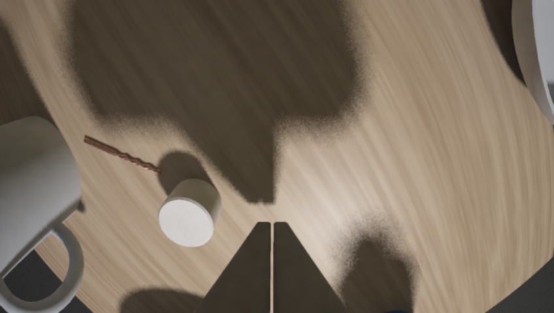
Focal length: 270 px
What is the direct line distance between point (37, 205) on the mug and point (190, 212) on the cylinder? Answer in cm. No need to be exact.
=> 9 centimeters.
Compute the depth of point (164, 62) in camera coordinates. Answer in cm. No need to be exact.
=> 12 centimeters.
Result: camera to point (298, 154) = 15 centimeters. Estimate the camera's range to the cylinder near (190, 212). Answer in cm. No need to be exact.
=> 13 centimeters.
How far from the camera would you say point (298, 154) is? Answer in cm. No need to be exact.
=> 15 centimeters.
